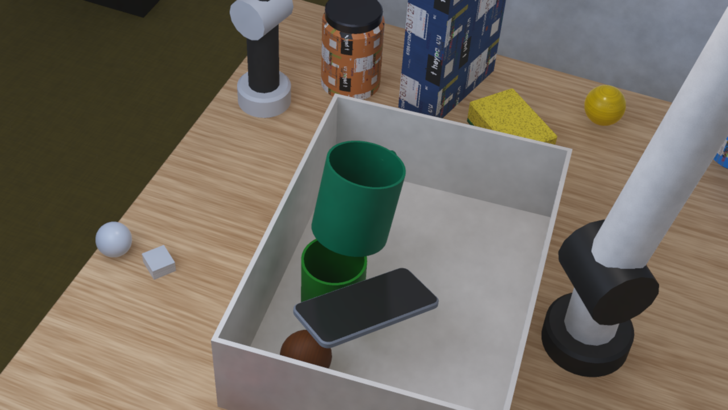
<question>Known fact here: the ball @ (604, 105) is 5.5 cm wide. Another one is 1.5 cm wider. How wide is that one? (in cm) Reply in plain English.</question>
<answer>Going by the figure you gave, it's 7 cm.</answer>
